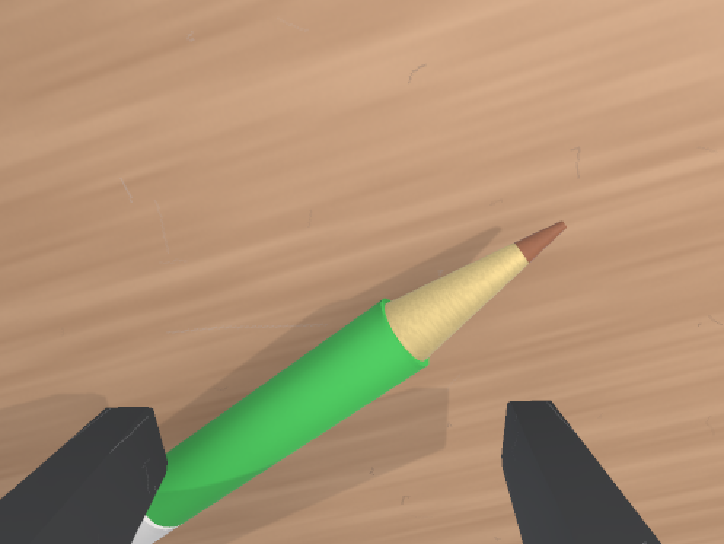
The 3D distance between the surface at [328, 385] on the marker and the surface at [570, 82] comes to 2.3 inches.
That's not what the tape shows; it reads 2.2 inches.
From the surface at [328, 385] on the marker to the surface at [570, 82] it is 2.2 inches.
